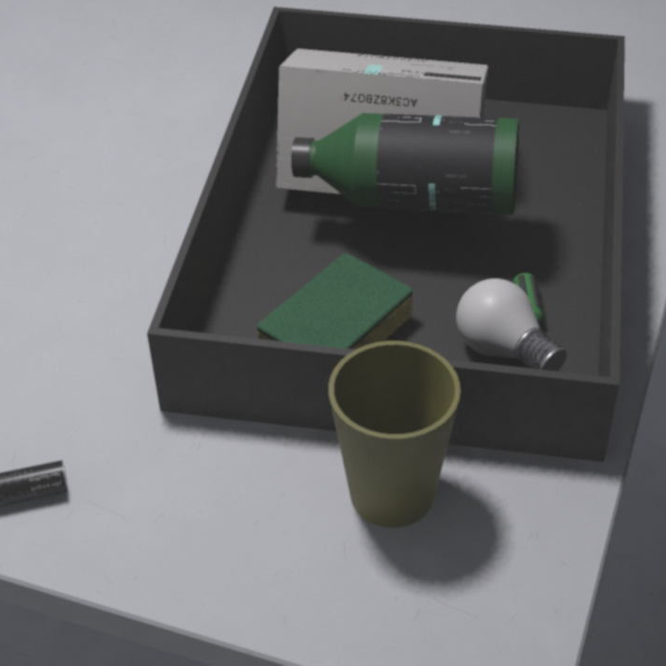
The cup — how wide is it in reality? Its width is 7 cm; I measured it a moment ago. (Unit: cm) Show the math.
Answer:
Real span = 7.0 cm (your figure)
So the width is 7.0 cm.
